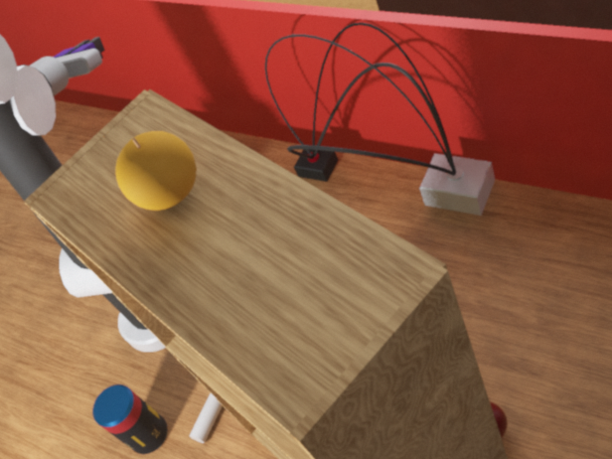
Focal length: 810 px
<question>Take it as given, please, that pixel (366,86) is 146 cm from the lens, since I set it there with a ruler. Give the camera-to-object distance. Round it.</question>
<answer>It's 146 cm, as stated.</answer>
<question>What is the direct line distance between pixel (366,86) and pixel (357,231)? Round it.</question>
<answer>85 cm</answer>
